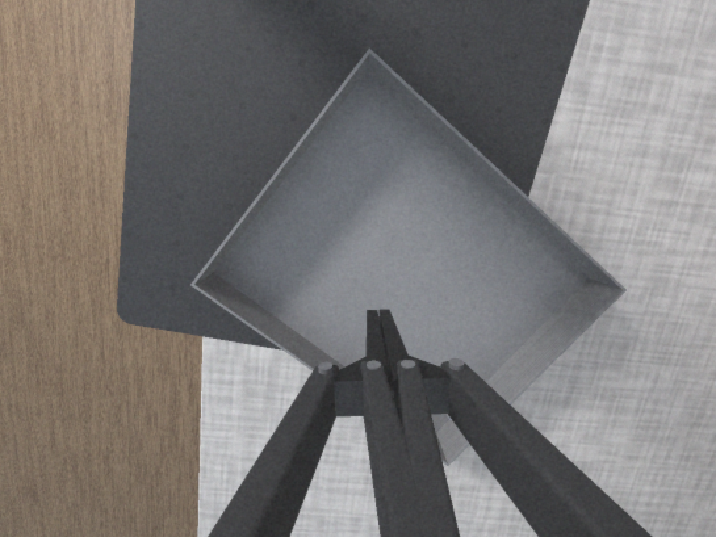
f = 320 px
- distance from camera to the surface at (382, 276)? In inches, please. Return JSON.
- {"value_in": 11.2}
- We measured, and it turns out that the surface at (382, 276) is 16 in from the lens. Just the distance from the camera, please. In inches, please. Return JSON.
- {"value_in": 16}
